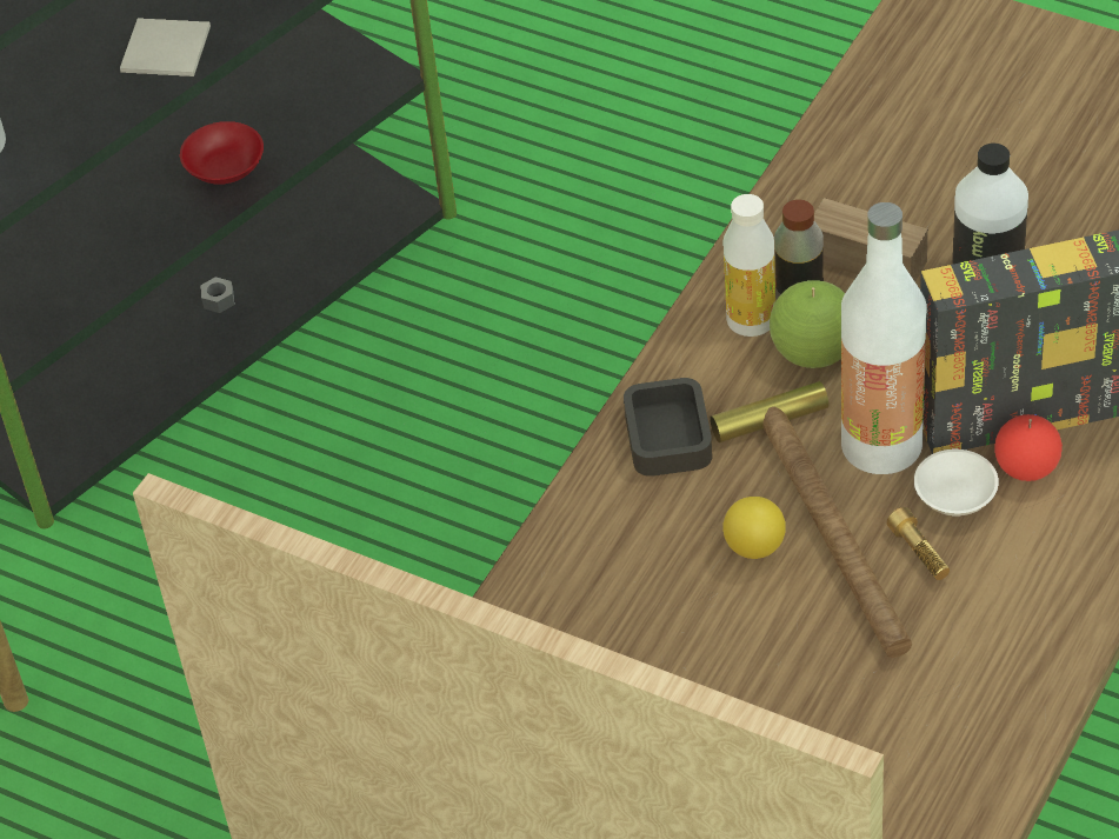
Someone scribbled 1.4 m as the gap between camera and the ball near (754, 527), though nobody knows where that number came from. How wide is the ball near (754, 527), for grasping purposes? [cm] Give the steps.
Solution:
Depth ≈ 269.3 cm
Endpoints: (724, 527), (784, 527)
Size in pixels = 784 - 724 = 60 px
Focal length ≈ 2990 px
Physical size = depth × size in pixels / focal length = 269.3 × 60 / 2990 = 5.4 cm
